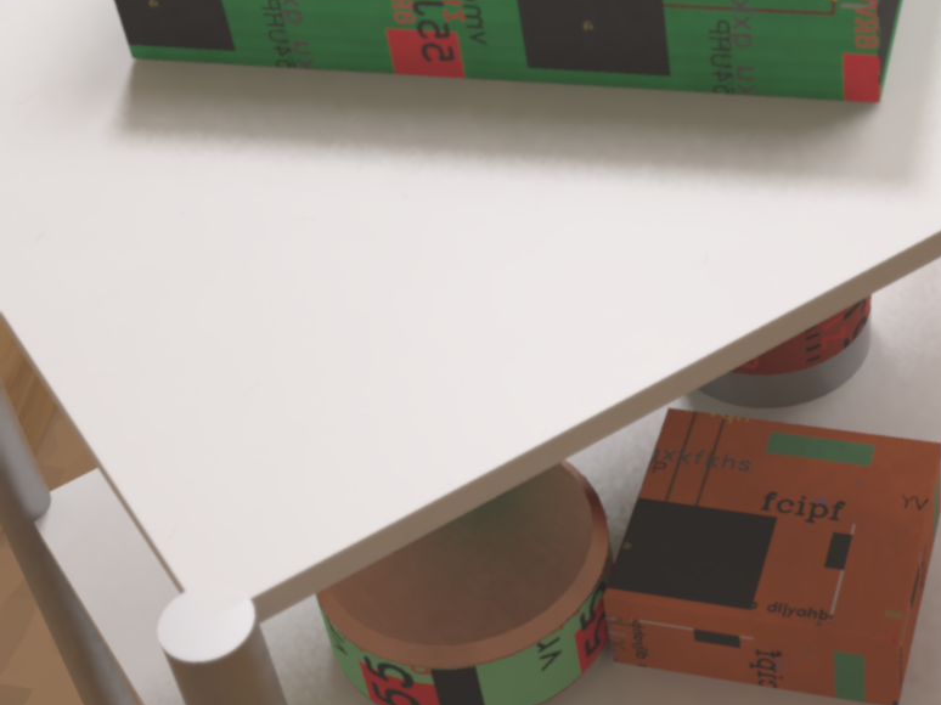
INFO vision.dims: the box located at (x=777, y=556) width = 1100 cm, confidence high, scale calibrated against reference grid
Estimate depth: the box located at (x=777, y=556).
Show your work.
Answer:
1100 cm can't be right, so I'll go by the picture.
Actual size ≈ 8.4 cm
Edges: (627, 528), (925, 576)
Size in the image = √((925 - 627)² + (576 - 528)²) = 302 px
Focal length ≈ 2150 px
Distance from the camera = focal length × actual size / size in the image = 2150 × 8.4 / 302 = 59.8 cm
